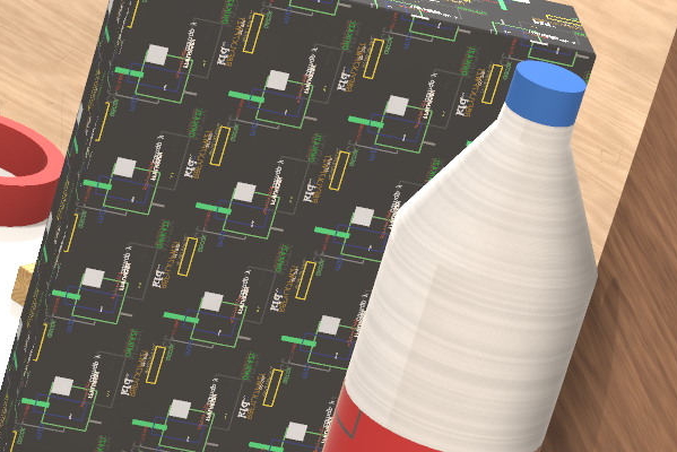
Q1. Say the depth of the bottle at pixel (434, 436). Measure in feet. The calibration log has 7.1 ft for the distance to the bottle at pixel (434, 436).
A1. Depth: 7.1 ft.

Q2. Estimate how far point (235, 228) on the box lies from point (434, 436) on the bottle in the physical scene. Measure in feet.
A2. I get 0.6 ft.

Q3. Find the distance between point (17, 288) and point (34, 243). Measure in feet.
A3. It comes to 0.3 ft.

